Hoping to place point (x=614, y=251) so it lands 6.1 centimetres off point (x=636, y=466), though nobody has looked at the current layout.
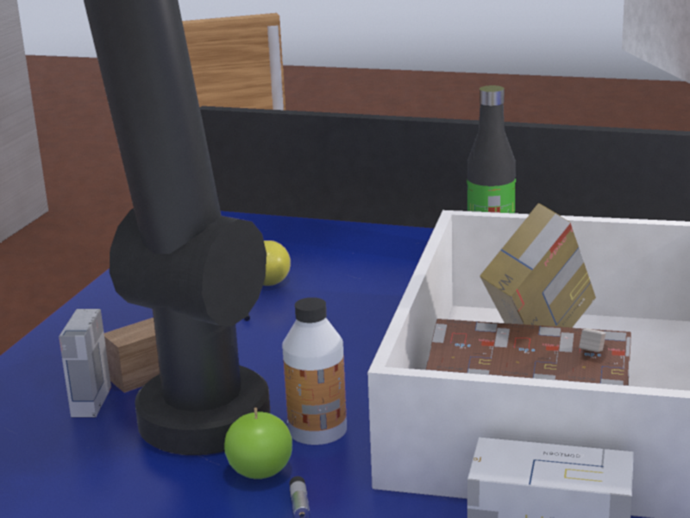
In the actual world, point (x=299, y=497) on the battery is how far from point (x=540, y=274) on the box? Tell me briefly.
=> Estimated: 31.9 centimetres.
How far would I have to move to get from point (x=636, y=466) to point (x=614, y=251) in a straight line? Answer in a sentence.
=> It comes to 39.1 centimetres.
